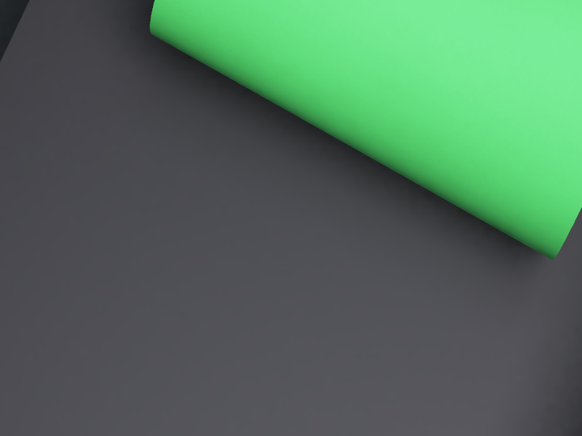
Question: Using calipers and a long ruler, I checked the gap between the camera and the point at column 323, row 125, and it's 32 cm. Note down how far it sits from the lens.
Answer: You said it's 32 cm.

